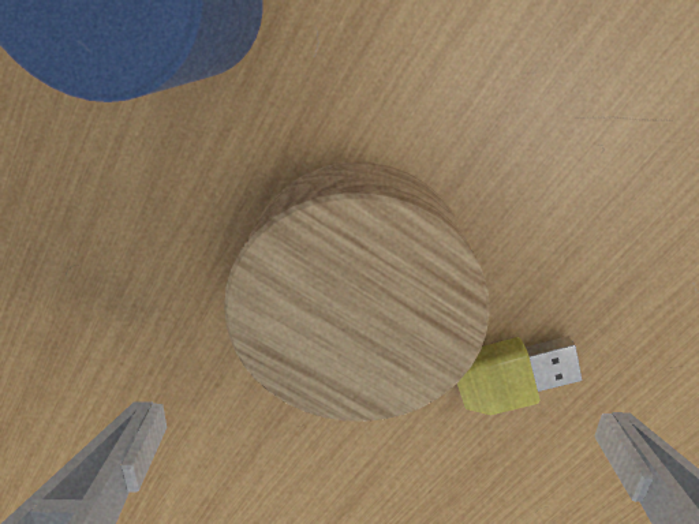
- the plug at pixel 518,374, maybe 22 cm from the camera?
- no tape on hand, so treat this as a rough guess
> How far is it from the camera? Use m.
0.126 meters
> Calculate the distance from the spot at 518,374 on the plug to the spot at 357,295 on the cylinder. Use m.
0.055 meters
